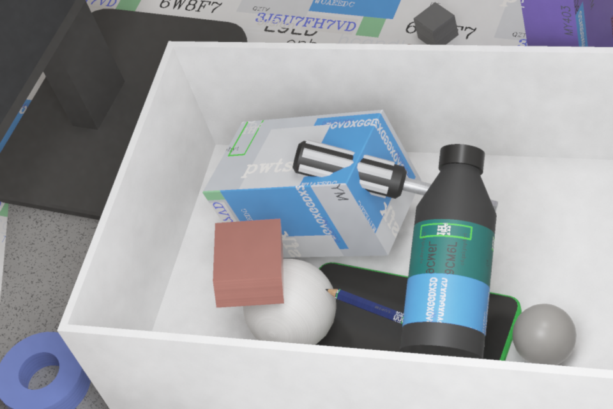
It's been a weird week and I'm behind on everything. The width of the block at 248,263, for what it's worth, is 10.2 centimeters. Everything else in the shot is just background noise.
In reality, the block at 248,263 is 10.2 centimeters wide.
